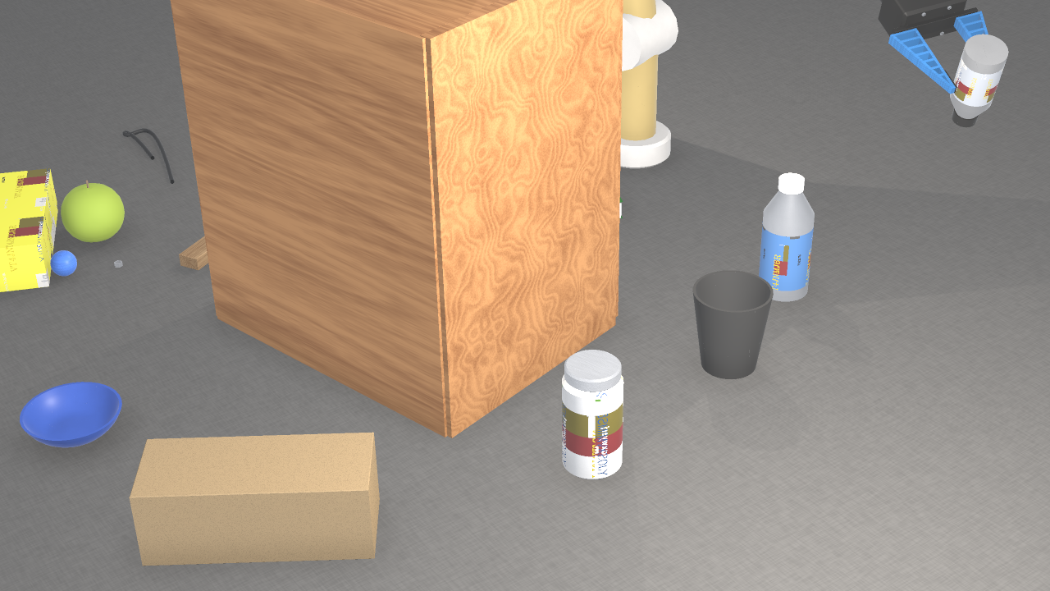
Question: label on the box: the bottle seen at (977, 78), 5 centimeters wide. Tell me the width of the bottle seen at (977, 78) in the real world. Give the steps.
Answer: Real size ≈ 5.0 cm (given)
So the width is 5.0 cm.
